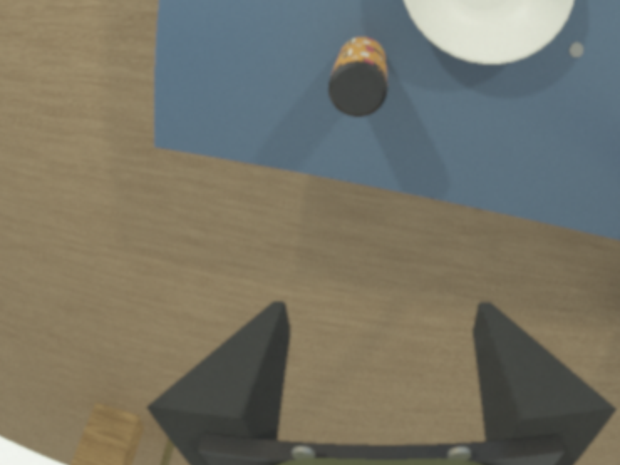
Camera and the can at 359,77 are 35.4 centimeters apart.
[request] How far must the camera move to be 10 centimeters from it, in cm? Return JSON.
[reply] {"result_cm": 25.4}
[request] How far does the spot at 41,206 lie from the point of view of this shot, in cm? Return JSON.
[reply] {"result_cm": 159.1}
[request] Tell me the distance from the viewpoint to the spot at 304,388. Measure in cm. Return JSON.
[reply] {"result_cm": 205.8}
